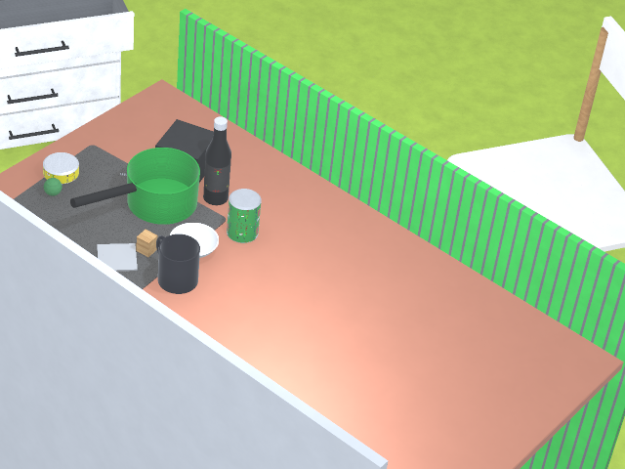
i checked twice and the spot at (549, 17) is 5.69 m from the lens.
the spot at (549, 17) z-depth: 5.69 m.
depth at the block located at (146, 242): 3.64 m.
